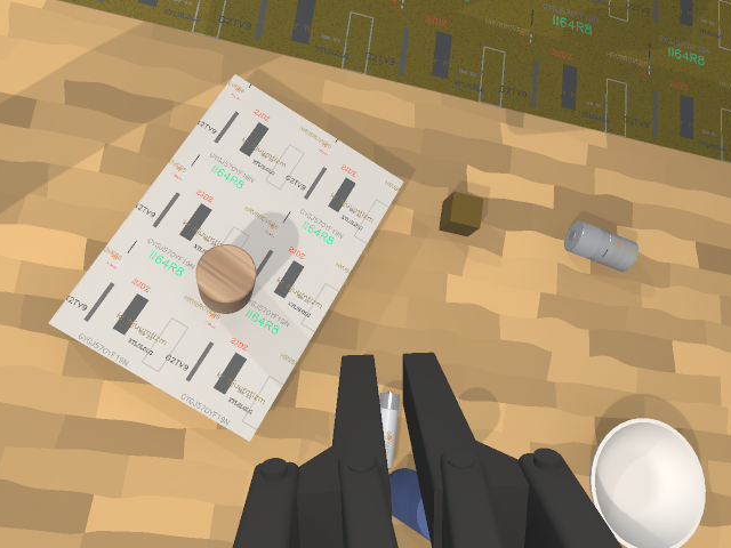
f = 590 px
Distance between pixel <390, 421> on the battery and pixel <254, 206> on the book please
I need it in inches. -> approx. 6.9 in
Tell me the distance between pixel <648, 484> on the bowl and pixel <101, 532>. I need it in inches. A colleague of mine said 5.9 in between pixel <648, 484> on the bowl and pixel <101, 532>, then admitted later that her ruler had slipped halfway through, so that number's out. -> approx. 15.4 in
